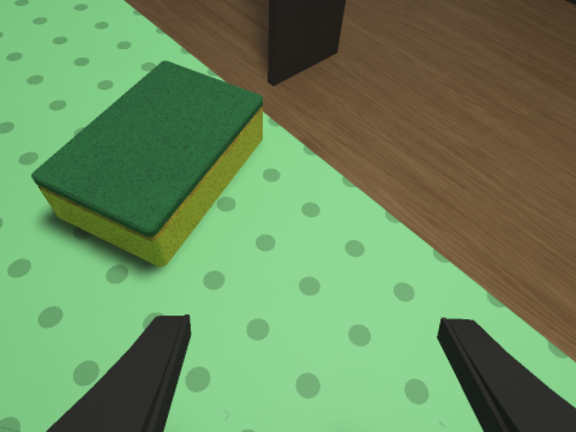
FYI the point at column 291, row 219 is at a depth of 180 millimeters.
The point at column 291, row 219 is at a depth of 180 millimeters.
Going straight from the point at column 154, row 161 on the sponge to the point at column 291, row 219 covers 59 millimeters.
